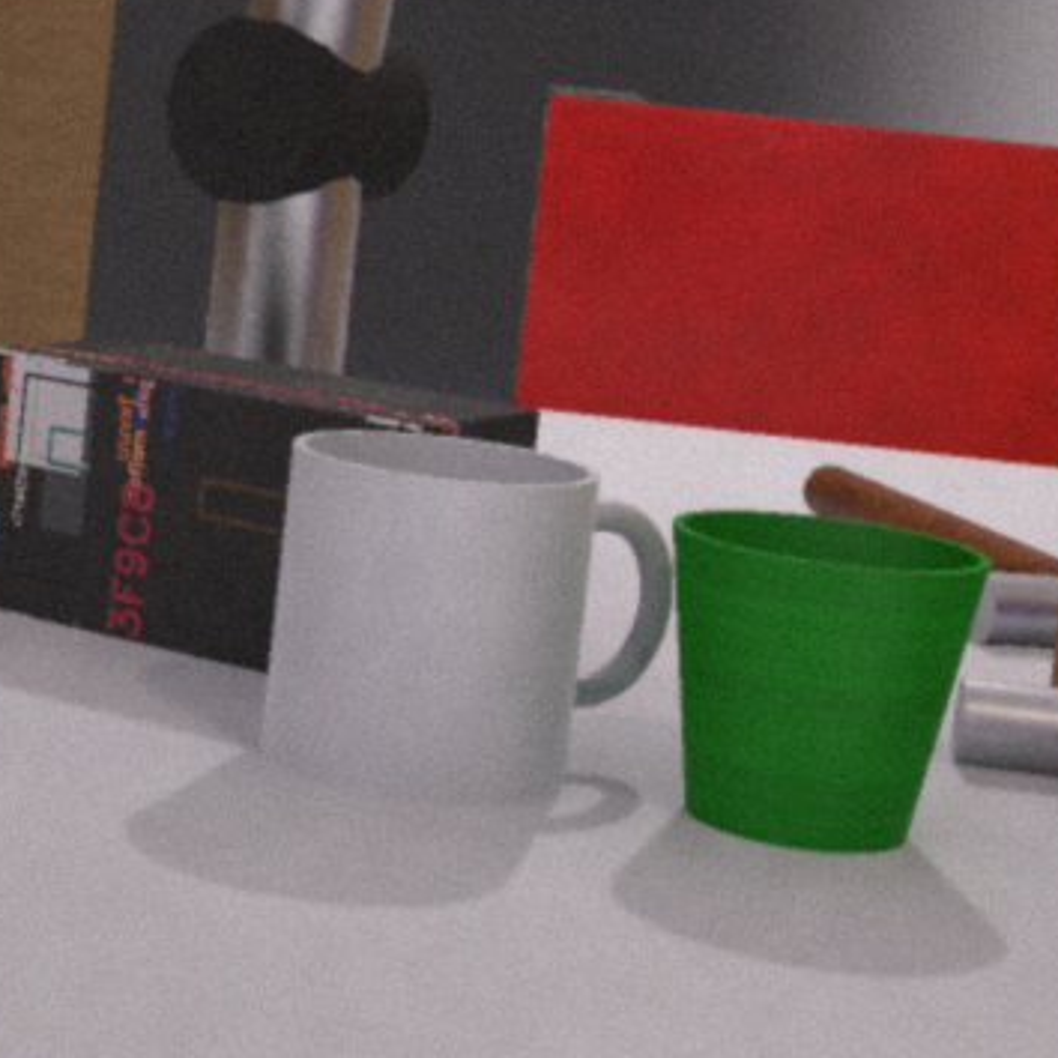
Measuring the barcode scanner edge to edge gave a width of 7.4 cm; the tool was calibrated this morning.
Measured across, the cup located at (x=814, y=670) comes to 7.1 cm.
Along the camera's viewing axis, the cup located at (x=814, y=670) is 85 cm out.
